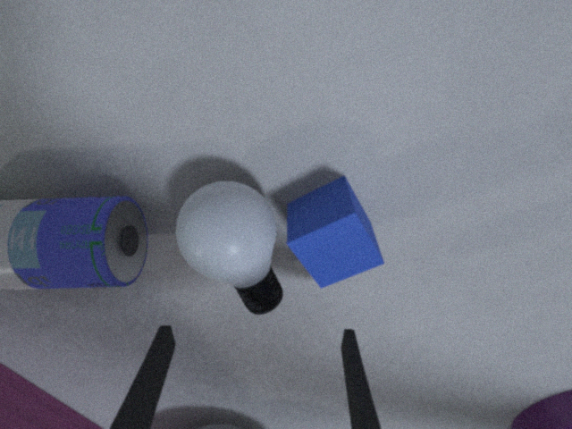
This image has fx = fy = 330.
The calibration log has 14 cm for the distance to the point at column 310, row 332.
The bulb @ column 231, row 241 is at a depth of 8 cm.
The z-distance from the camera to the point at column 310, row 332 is 14 cm.
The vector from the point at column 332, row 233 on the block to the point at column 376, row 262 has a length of 1.6 cm.
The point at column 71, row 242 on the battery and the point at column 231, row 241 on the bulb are 4.1 cm apart.
